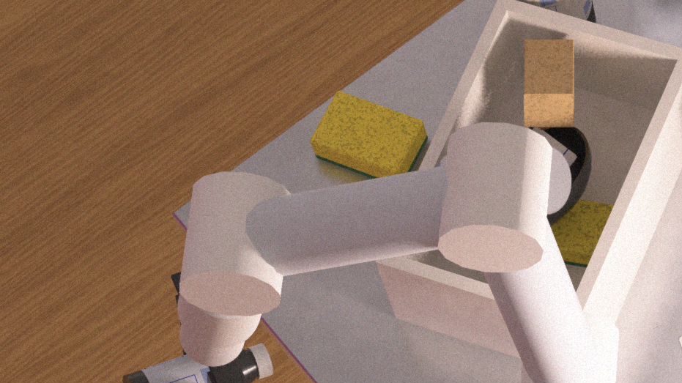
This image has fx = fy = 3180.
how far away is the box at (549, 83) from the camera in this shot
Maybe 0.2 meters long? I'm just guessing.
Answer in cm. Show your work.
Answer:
True size ~ 8.4 cm
Endpoints: (548, 39), (548, 126)
Size in the image = 126 - 39 = 87 px
Depth = focal length * true size / size in the image = 3180 * 8.4 / 87 = 307.0 cm
